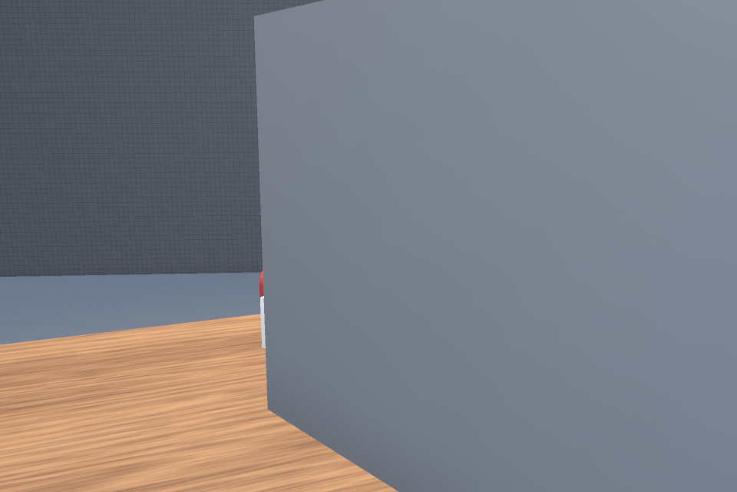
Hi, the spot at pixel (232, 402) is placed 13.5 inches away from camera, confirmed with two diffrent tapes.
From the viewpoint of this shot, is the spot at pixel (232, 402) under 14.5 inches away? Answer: Yes
